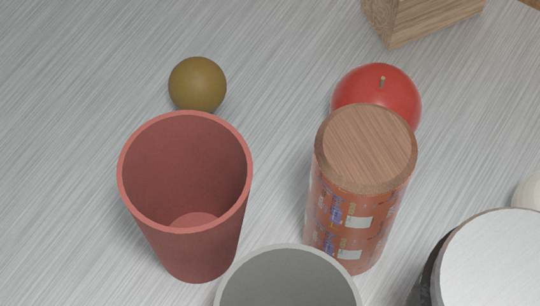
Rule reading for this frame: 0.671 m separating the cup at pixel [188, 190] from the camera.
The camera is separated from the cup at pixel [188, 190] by 0.671 m.
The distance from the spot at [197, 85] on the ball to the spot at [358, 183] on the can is 0.218 m.
